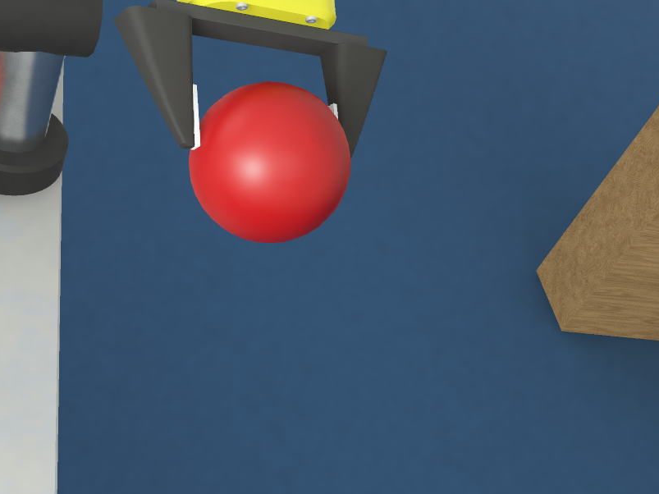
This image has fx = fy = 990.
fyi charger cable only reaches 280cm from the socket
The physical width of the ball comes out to 6.1cm.
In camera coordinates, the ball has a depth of 37.8cm.
